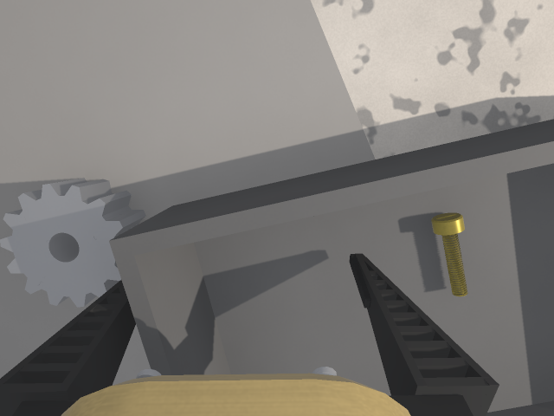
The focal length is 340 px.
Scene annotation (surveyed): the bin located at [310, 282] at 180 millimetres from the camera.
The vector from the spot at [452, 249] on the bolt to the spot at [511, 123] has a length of 68 millimetres.
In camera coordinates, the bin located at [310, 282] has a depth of 180 millimetres.
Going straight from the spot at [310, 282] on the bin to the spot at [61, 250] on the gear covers 123 millimetres.
